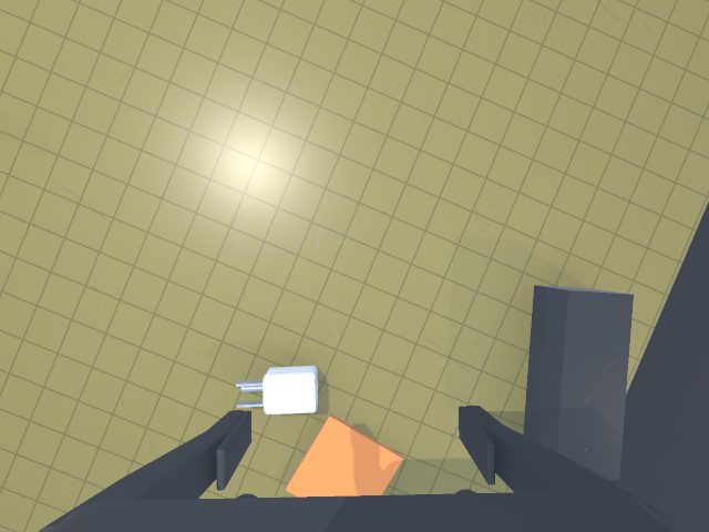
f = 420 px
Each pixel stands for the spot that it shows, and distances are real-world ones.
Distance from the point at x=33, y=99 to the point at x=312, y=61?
around 7 in
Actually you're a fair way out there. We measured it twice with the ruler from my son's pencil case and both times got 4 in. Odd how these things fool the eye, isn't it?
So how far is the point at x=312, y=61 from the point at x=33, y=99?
4 in
